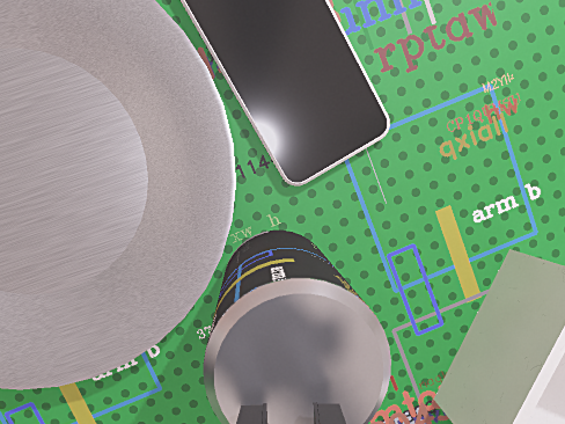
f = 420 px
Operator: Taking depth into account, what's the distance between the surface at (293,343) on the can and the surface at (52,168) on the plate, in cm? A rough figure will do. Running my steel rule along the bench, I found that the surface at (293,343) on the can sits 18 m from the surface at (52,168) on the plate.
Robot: About 18 cm, going by the photo. Is 18 m a typo?
